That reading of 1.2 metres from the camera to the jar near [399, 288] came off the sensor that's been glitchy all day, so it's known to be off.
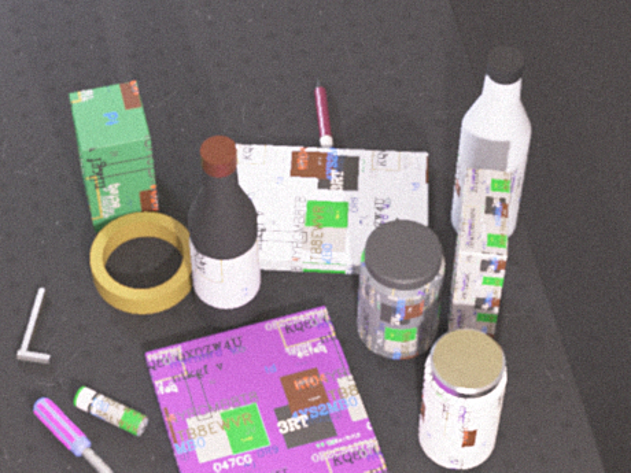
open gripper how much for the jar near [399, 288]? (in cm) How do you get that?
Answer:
Depth ≈ 148.8 cm
Endpoints: (360, 287), (441, 291)
Span in the image = √((441 − 360)² + (291 − 287)²) = 81 px
Focal length ≈ 1740 px
Actual span = depth × span in the image ÷ focal length = 148.8 × 81 ÷ 1740 = 6.9 cm
